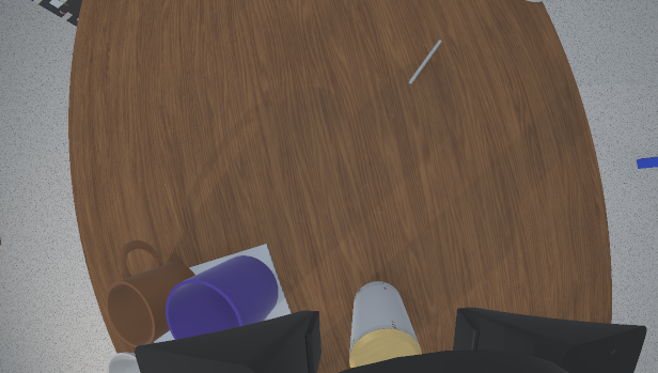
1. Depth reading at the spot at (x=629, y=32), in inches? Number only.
40.3
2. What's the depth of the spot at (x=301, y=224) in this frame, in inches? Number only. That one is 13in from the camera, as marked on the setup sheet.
13
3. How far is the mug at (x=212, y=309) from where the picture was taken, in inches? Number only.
11.9
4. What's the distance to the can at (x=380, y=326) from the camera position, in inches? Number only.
7.7
